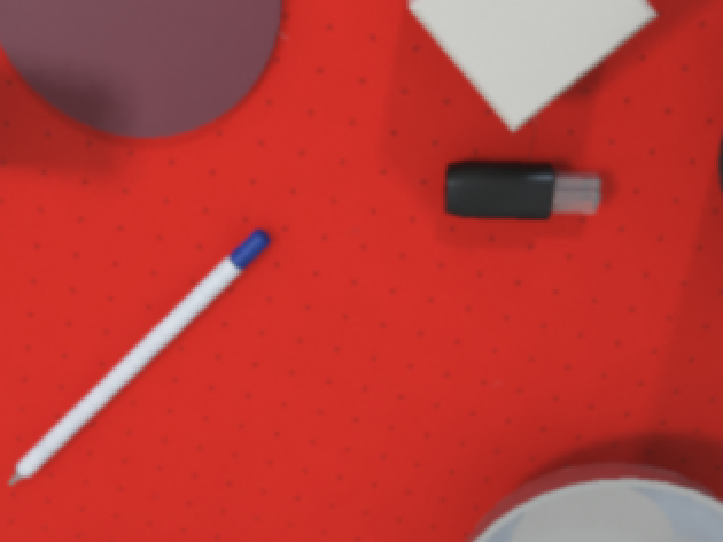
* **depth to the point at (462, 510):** 37cm
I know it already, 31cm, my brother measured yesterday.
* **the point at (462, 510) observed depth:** 31cm
